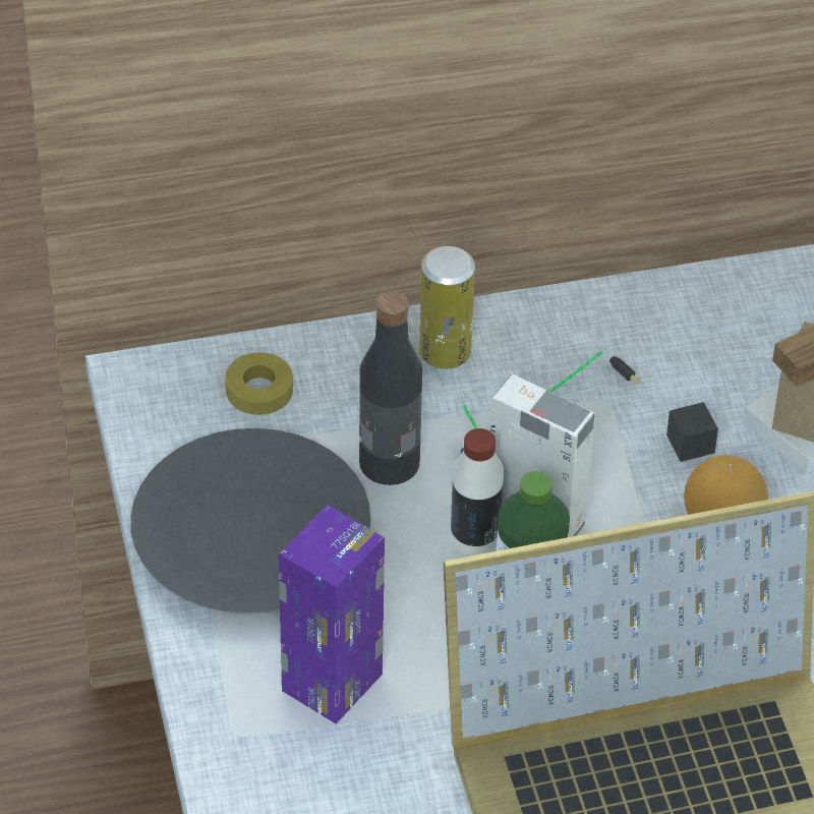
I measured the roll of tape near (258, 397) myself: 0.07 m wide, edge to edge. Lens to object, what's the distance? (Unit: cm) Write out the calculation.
True size ≈ 7.0 cm (from the question)
Opposite edges: (226, 383), (292, 383)
Size in the image = 292 − 226 = 66 px
Focal length ≈ 3140 px
Depth = focal length × true size ÷ size in the image = 3140 × 7.0 ÷ 66 = 333.0 cm
